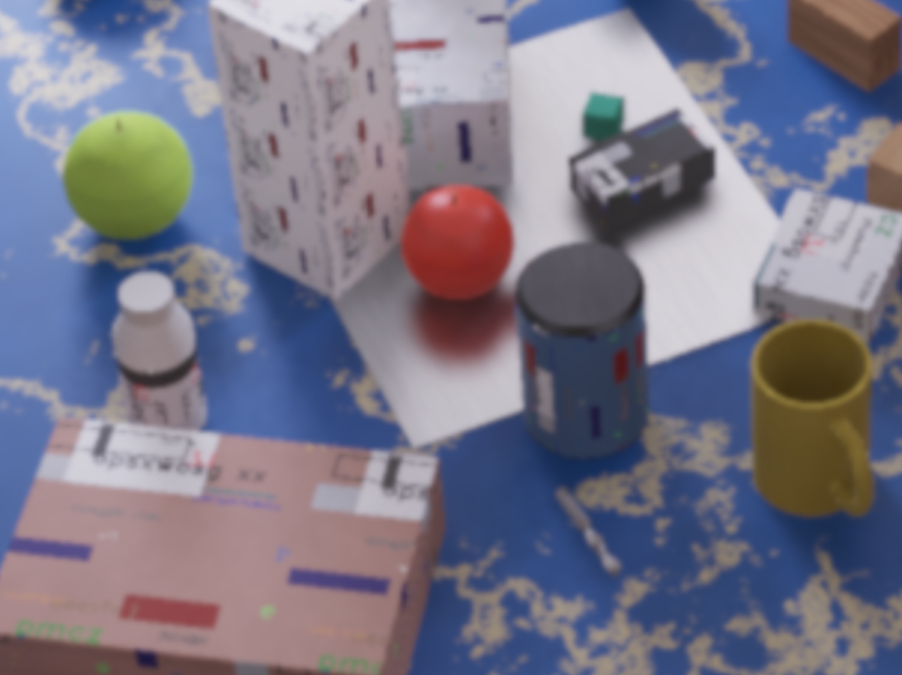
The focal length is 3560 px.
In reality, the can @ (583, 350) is 0.07 metres wide.
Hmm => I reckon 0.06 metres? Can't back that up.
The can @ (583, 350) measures 0.07 metres across.
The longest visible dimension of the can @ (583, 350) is 0.13 metres.
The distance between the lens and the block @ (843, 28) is 2.25 metres.
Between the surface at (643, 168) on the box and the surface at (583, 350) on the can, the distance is 0.22 metres.
